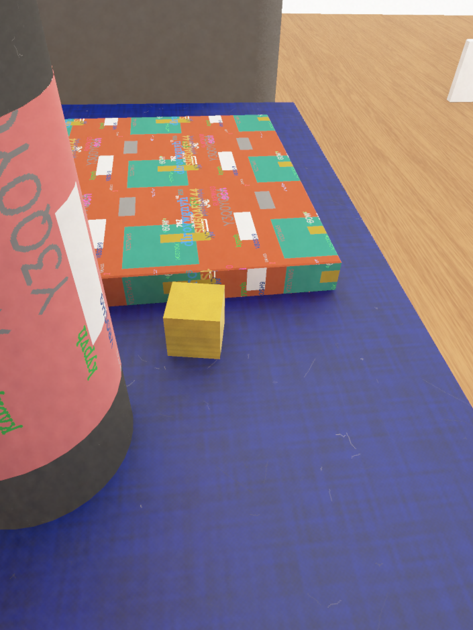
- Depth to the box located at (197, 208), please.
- Approx. 0.326 meters
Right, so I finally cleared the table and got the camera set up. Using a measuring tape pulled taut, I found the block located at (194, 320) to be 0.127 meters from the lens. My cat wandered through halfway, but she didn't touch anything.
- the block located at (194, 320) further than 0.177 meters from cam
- No
